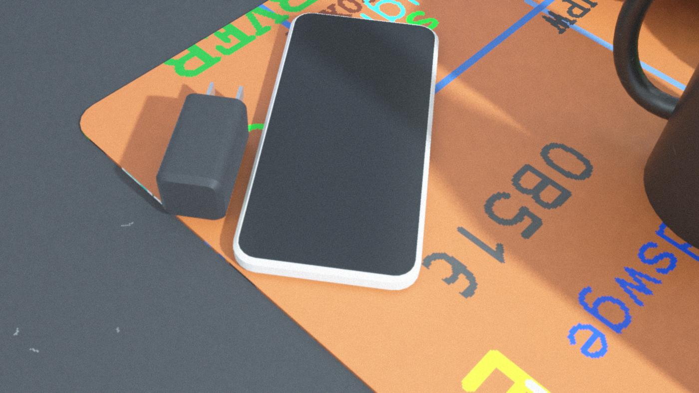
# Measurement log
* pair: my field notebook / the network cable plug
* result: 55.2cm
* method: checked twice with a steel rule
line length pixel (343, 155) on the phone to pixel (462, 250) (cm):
6.2
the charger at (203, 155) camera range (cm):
29.5
